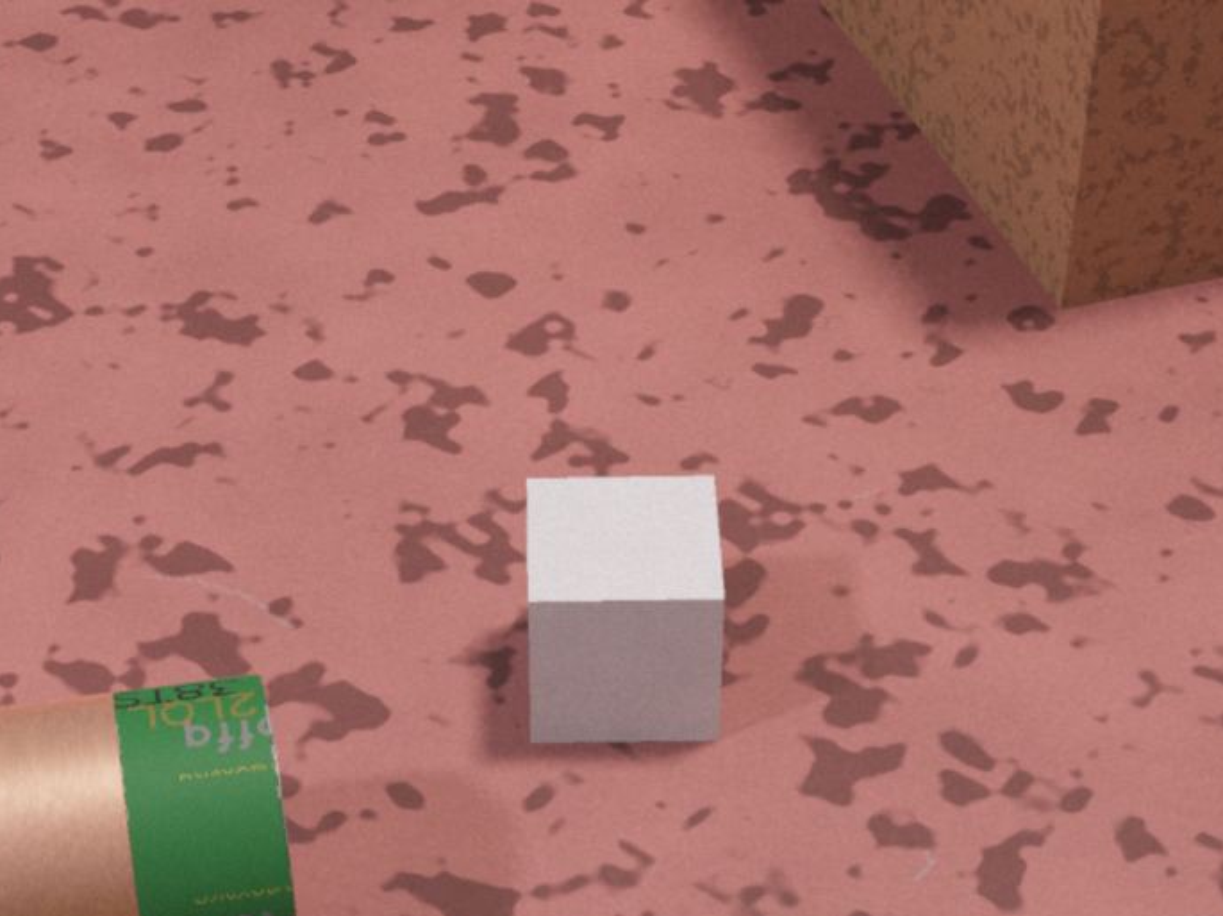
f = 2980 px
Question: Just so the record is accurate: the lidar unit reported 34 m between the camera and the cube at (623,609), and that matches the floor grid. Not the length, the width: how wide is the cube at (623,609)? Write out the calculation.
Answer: 34 m can't be right, so I'll go by the picture.
Distance ≈ 33.7 cm
Edges: (528, 610), (723, 608)
Size in the image = √((723 − 528)² + (610 − 608)²) = 195 px
Physical size = distance × size in the image ÷ focal length = 33.7 × 195 ÷ 2980 = 2.2 cm
